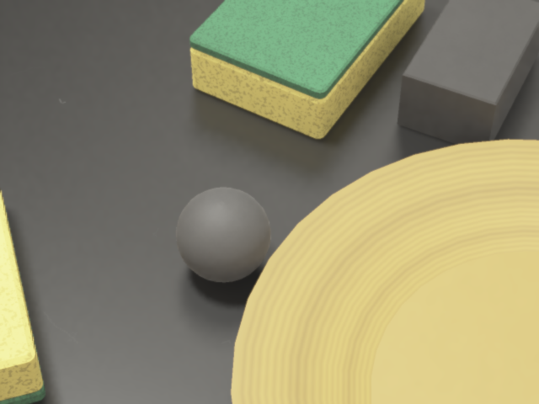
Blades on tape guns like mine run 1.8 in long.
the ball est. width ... 1.5 in
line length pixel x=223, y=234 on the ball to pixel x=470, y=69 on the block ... 5.9 in
